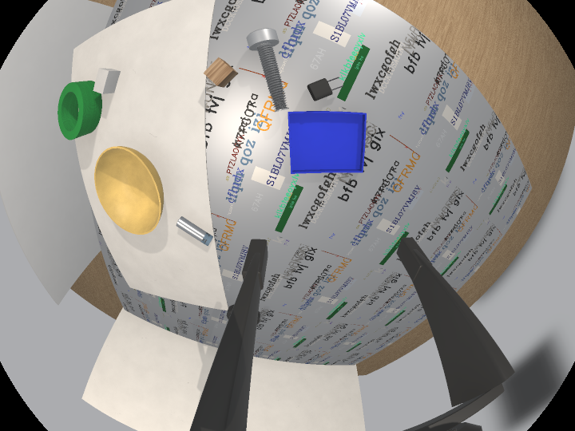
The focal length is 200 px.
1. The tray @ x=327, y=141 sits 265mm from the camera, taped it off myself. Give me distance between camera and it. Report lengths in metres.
0.265 meters.
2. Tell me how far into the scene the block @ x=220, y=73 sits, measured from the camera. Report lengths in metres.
About 0.194 meters.
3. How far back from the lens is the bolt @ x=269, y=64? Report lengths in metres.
About 0.192 meters.
